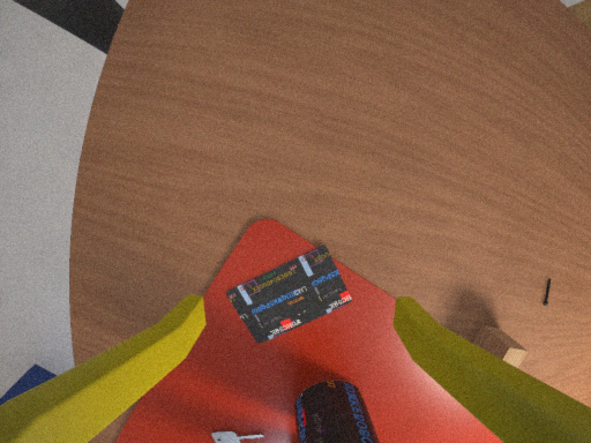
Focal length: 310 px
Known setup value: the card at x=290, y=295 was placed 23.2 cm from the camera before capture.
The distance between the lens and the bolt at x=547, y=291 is 25.3 cm.
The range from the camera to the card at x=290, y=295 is 23.2 cm.
